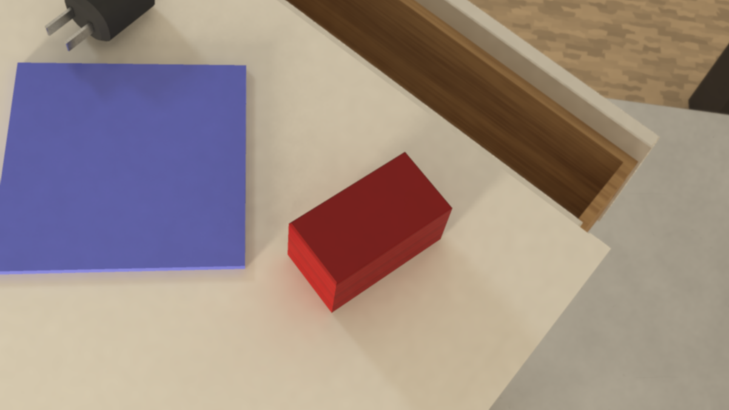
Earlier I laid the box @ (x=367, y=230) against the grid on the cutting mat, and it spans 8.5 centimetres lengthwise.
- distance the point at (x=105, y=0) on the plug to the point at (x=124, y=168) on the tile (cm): 10.1
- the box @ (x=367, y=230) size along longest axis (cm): 8.5
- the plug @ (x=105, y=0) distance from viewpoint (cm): 54.8
